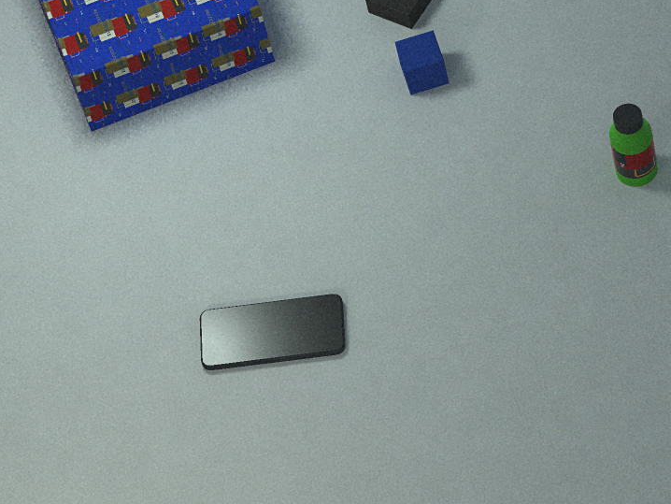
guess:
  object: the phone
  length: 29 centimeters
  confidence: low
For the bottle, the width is 4 centimeters.
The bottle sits 436 centimeters from the camera.
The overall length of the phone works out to 15 centimeters.
